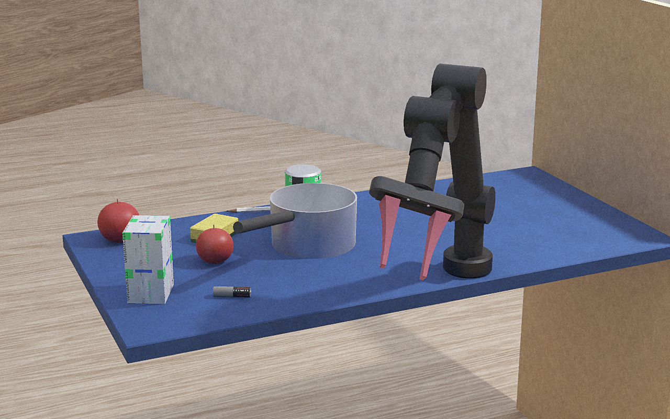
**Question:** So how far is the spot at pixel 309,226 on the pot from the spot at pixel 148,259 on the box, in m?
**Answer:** 0.34 metres

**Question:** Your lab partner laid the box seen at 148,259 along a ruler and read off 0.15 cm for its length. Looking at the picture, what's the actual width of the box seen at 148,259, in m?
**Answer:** 0.09 metres

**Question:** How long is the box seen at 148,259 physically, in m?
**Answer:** Roughly 0.15 metres. The 0.15 cm figure must have the wrong number or unit.

